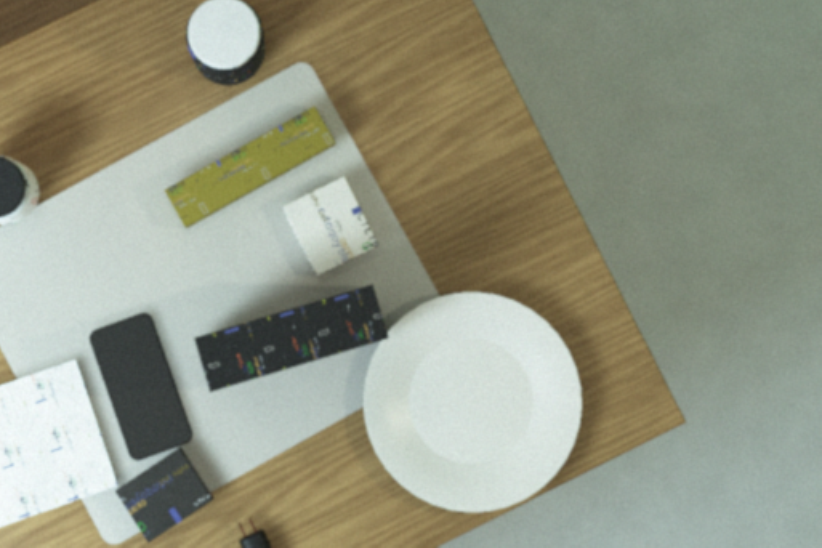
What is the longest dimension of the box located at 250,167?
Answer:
0.2 m
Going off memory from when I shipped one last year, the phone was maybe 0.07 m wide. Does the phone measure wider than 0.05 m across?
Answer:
Yes
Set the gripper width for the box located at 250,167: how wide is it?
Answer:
0.05 m
